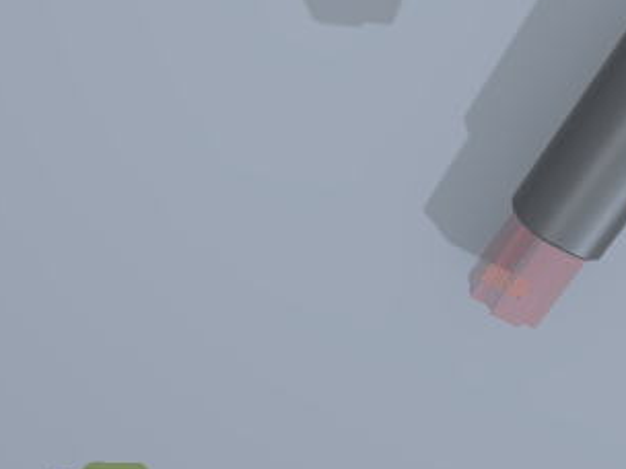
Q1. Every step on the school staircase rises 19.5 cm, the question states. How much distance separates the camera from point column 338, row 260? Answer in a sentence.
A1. The distance from the camera to point column 338, row 260 is 15 cm.

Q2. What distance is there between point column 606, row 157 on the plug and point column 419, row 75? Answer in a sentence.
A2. The Euclidean distance from point column 606, row 157 on the plug to point column 419, row 75 measures 3 cm.

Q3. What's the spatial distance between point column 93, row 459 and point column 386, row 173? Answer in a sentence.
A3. Point column 93, row 459 and point column 386, row 173 are 8.2 cm apart.

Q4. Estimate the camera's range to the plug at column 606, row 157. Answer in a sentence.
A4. The camera is separated from the plug at column 606, row 157 by 12.2 cm.

